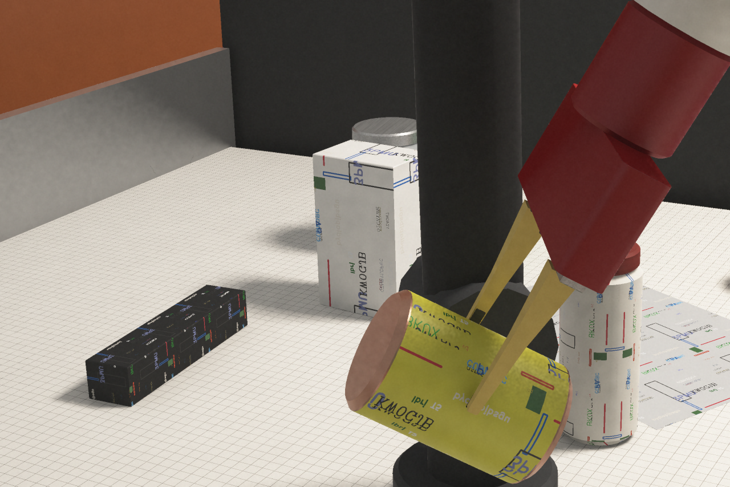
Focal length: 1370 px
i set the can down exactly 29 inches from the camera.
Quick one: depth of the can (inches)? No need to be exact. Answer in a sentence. The answer is 29 inches.
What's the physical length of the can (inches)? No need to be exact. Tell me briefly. 5 inches end to end.
